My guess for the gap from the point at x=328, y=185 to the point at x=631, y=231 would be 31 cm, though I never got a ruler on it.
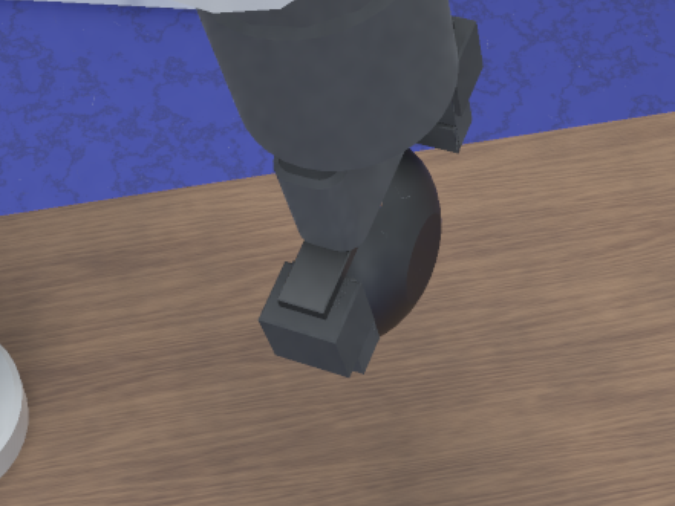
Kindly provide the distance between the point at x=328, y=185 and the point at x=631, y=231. Approximately 60.1 cm
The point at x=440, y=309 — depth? Approximately 99.7 cm
